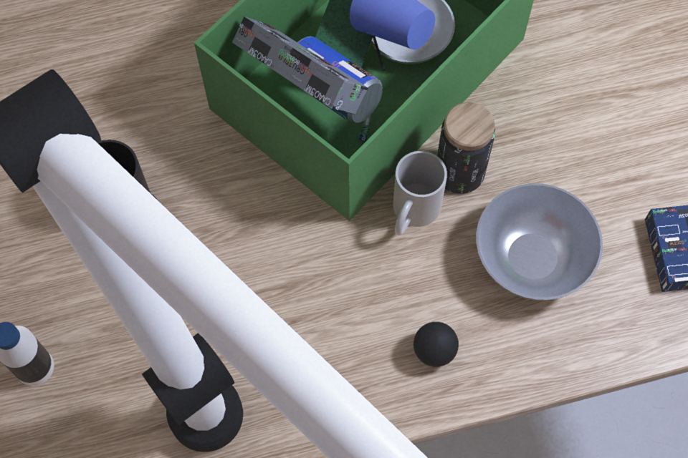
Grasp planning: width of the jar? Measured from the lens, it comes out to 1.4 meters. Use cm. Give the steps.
Distance ≈ 140.0 cm, as given
Edge pixels: (439, 141), (489, 154)
Size in the image = sqrt((489 - 439)^2 + (154 - 141)^2) = 52 px
Focal length ≈ 1120 px
Physical size = distance * size in the image / focal length = 140.0 * 52 / 1120 = 6.5 cm
